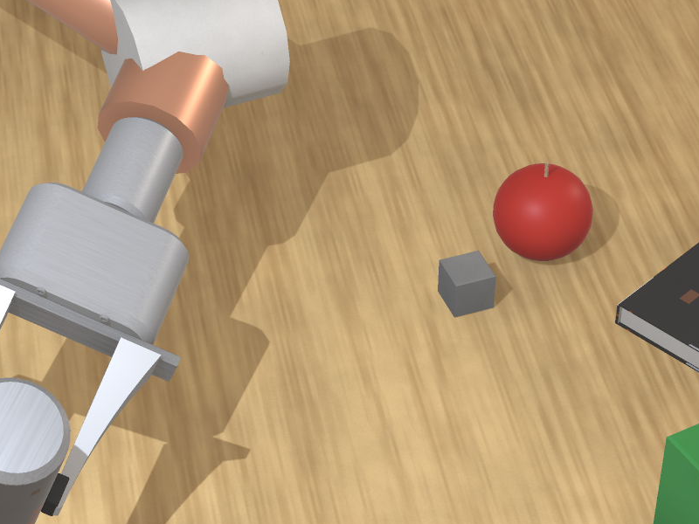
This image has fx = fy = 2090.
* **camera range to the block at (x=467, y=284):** 124.7 centimetres.
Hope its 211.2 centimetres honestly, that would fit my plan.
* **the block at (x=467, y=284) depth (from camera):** 124.7 centimetres.
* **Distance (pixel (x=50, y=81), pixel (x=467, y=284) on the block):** 36.7 centimetres.
